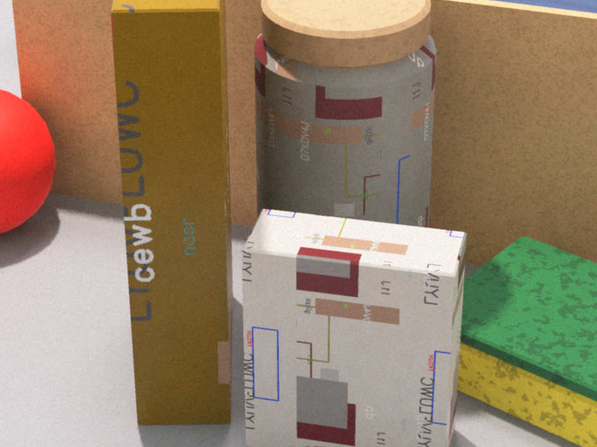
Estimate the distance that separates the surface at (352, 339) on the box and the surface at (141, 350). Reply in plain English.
About 8 centimeters apart.
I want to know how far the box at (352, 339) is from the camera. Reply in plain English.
Around 56.9 centimeters.
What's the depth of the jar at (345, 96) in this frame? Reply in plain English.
59.9 centimeters or so.
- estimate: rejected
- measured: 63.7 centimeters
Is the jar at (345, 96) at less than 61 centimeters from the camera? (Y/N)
N
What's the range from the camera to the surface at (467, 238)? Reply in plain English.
The camera is 74.9 centimeters from the surface at (467, 238).
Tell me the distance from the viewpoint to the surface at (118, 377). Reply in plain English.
Depth: 68.2 centimeters.
